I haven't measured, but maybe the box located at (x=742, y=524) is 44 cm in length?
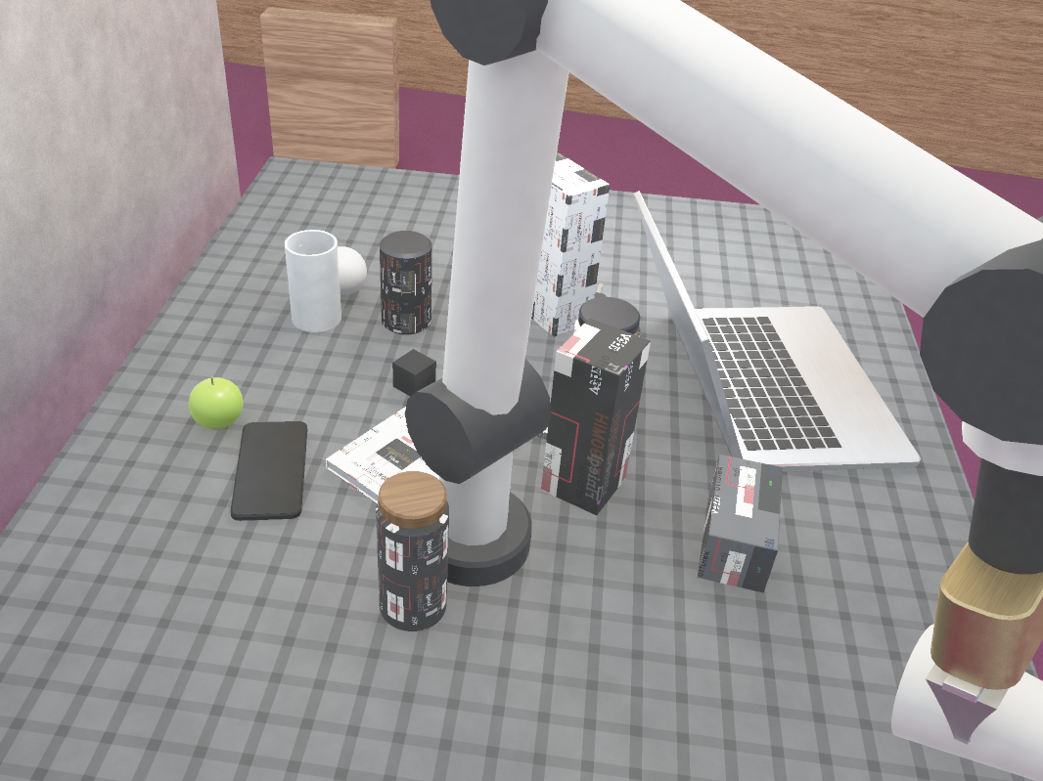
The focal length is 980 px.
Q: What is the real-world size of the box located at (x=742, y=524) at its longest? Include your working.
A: Depth ≈ 98.2 cm
Edges: (734, 585), (751, 461)
Apparent span = √((751 − 734)² + (585 − 461)²) = 125 px
Real span = depth × apparent span ÷ focal length = 98.2 × 125 ÷ 980 = 12.5 cm
